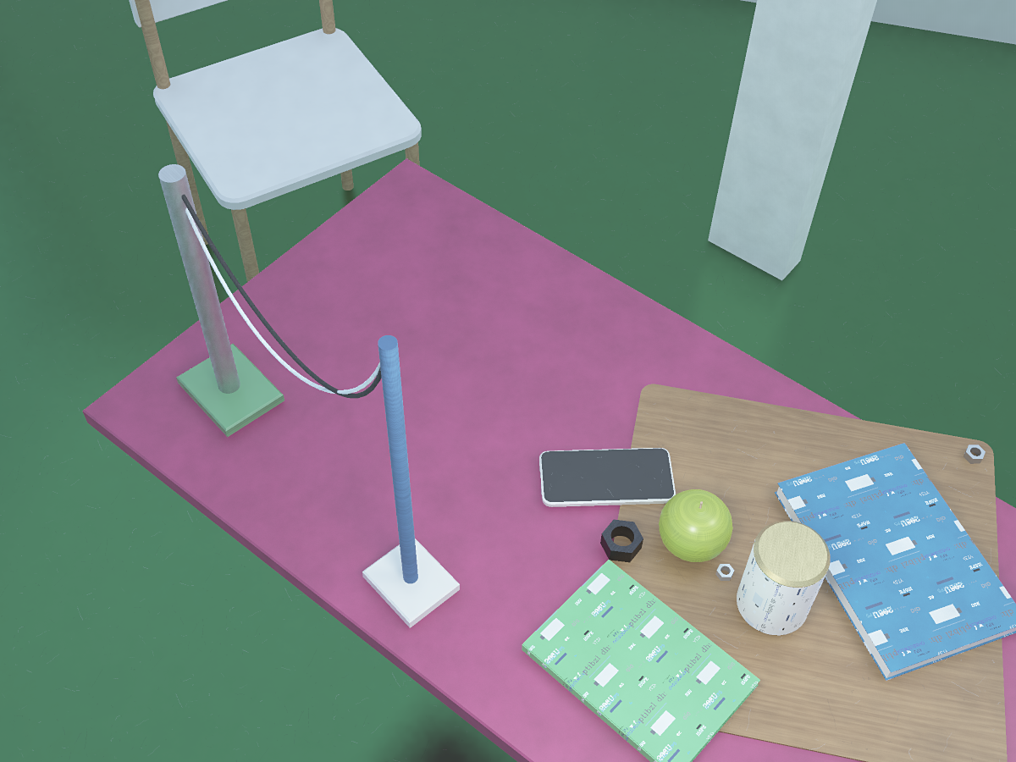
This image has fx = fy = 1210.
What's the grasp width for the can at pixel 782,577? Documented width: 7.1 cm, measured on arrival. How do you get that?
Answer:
Real span: about 7.1 cm (as stated)
No estimate is needed, so the answer is 7.1 cm.
